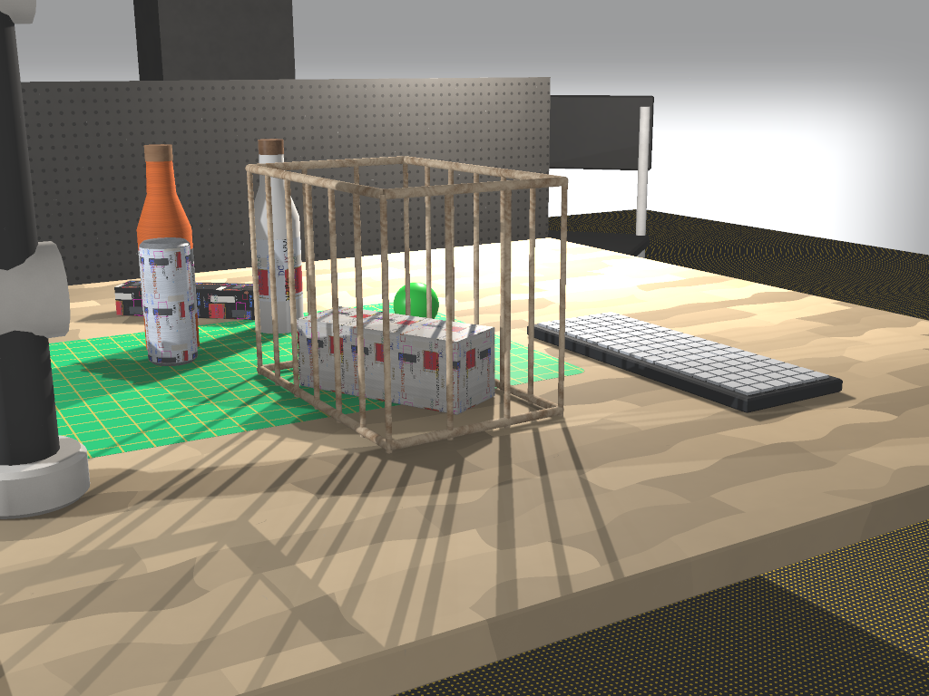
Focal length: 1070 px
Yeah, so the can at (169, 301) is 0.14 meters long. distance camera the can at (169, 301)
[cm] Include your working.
Physical size ≈ 14.0 cm (given)
Edge pixels: (163, 237), (173, 365)
Size in the image = √((173 − 163)² + (365 − 237)²) = 128 px
Depth = focal length × physical size / size in the image = 1070 × 14.0 / 128 = 117.0 cm
